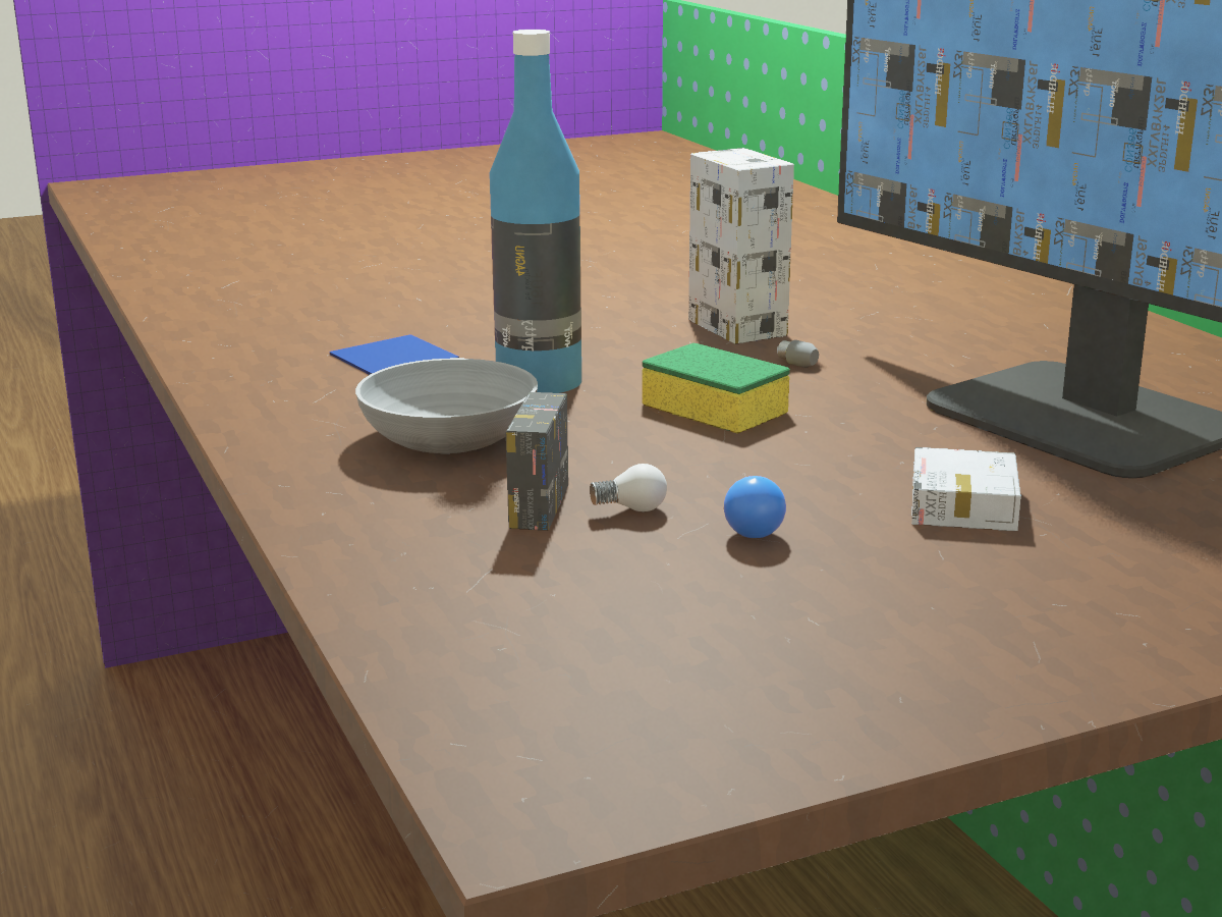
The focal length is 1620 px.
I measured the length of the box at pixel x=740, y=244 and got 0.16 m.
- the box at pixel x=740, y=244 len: 0.16 m
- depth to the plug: 1.265 m
